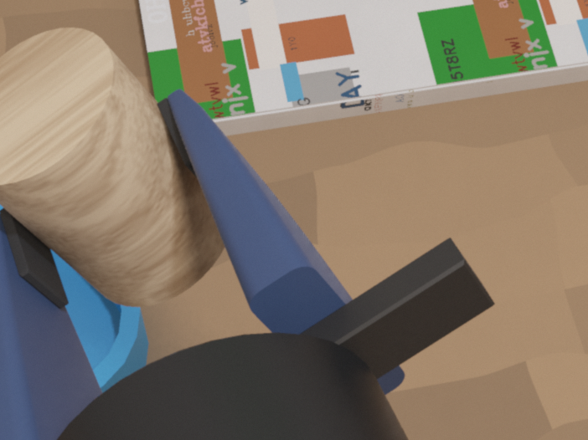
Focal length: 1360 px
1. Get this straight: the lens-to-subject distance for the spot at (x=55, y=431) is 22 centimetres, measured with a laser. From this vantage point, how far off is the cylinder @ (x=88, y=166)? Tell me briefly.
The cylinder @ (x=88, y=166) sits 24 centimetres from the camera.
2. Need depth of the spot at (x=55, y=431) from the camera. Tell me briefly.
The spot at (x=55, y=431) is at a depth of 22 centimetres.
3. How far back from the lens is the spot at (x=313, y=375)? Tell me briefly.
The spot at (x=313, y=375) has a depth from the camera of 19.6 centimetres.
